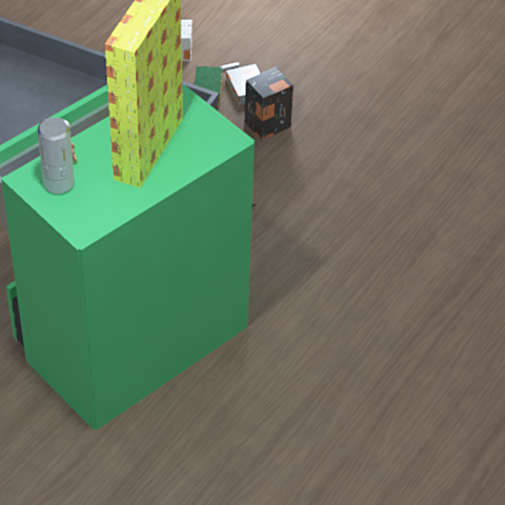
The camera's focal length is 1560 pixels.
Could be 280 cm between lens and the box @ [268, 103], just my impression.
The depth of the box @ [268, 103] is 335 cm.
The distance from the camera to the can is 255 cm.
